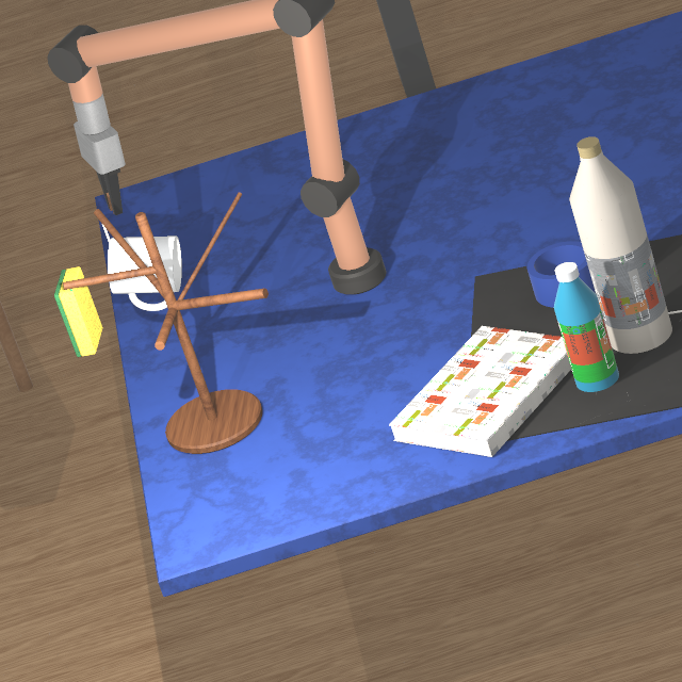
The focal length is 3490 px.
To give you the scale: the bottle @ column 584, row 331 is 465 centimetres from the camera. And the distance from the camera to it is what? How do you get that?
Depth: about 465.0 cm (your figure)
So the depth is 465.0 cm.
